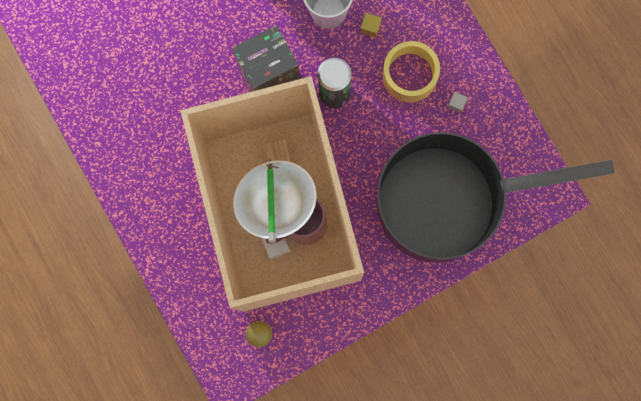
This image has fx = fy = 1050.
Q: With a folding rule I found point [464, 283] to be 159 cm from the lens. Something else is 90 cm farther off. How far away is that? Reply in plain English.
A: Going by the figure you gave, it's 249 cm.
